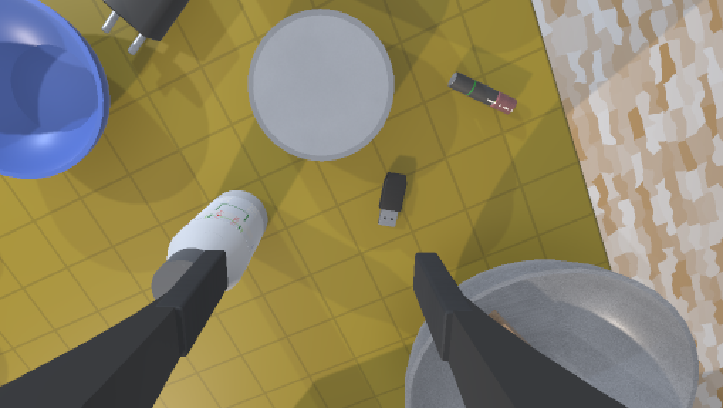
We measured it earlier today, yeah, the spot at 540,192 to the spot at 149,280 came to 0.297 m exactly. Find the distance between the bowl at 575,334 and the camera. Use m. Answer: 0.292 m
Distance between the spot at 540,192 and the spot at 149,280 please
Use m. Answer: 0.297 m
